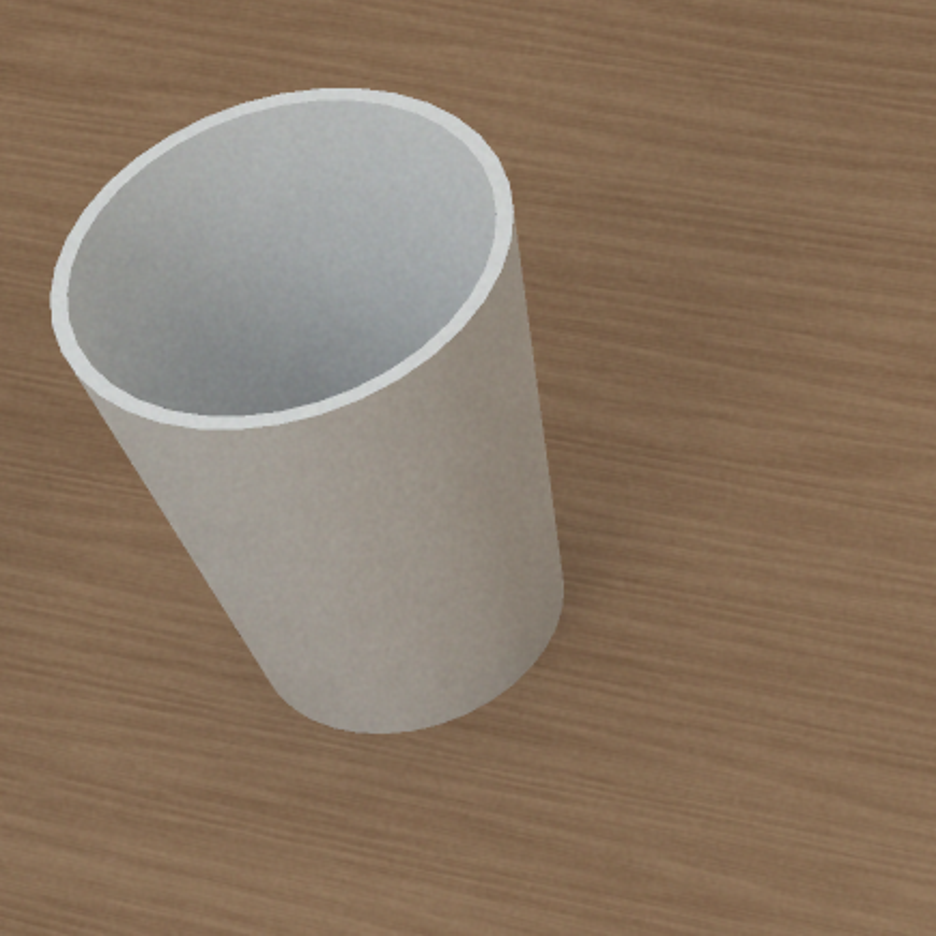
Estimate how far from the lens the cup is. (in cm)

103

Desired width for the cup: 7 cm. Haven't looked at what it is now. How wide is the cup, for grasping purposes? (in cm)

7.3

